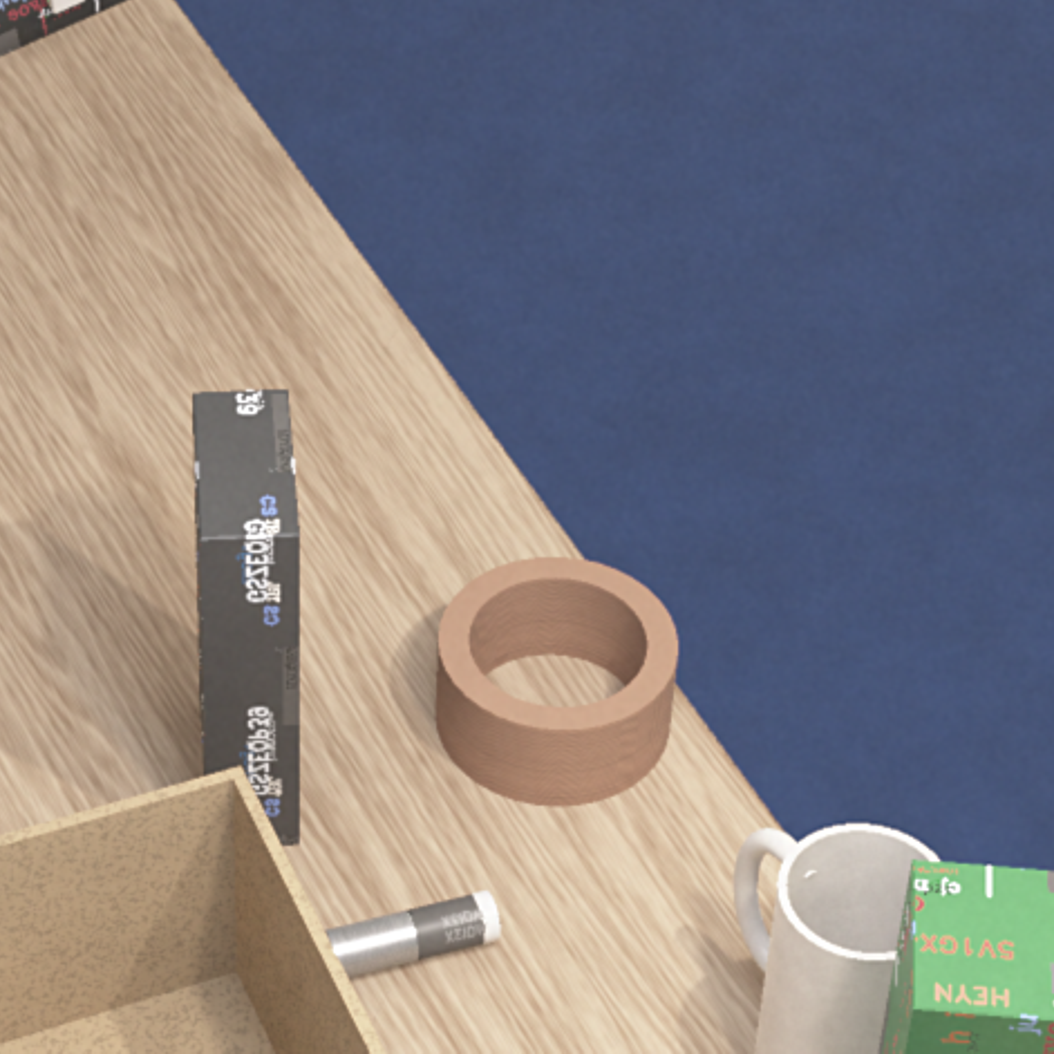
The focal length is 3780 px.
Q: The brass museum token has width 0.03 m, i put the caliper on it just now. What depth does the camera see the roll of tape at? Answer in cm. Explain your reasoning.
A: True size ≈ 9.8 cm
Edge pixels: (438, 672), (672, 690)
Apparent size = √((672 - 438)² + (690 - 672)²) = 235 px
Distance from the camera = focal length × true size / apparent size = 3780 × 9.8 / 235 = 157.6 cm
